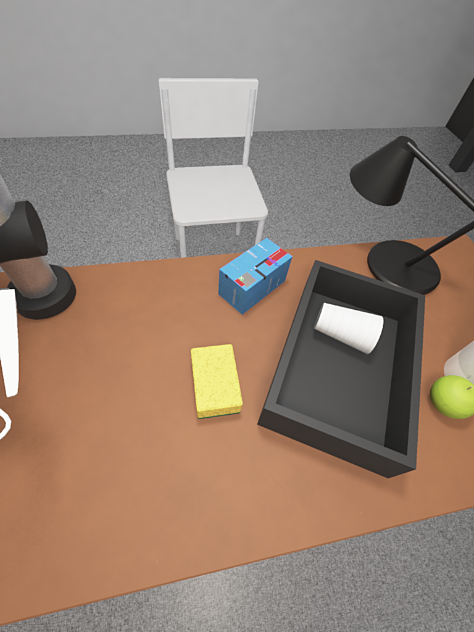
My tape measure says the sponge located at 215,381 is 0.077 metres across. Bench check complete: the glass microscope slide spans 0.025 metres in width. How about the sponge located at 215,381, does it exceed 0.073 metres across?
Yes
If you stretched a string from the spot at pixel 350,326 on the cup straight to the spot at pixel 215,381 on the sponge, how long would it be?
Approximately 0.281 metres
